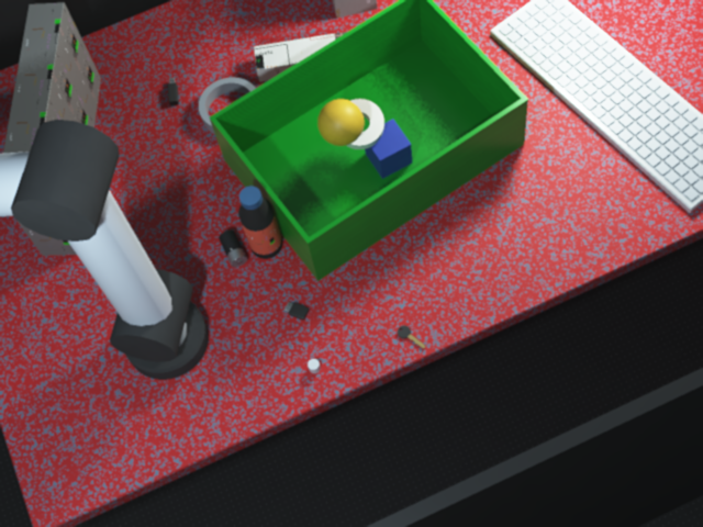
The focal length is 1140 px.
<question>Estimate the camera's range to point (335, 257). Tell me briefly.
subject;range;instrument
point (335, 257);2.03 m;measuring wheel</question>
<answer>The depth is 2.03 m.</answer>
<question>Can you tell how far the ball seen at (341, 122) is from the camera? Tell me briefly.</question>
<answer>The camera is 2 m from the ball seen at (341, 122).</answer>
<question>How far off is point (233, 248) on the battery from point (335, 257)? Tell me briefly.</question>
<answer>I get 0.19 m.</answer>
